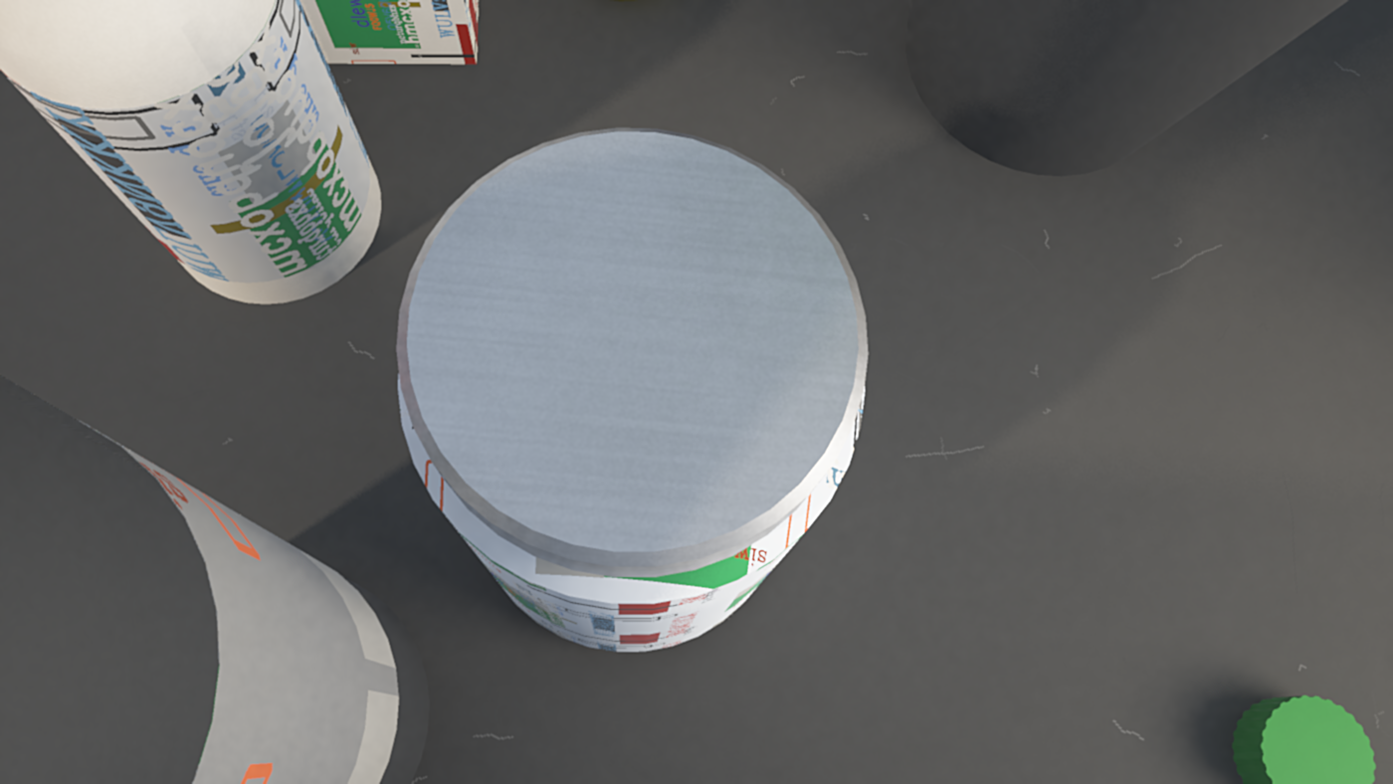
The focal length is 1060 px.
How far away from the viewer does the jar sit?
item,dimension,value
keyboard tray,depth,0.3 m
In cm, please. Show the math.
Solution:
Actual size ≈ 8.1 cm
Edges: (463, 537), (803, 198)
Size in pixels = √((803 − 463)² + (537 − 198)²) = 480 px
Depth = focal length × actual size / size in pixels = 1060 × 8.1 / 480 = 17.9 cm
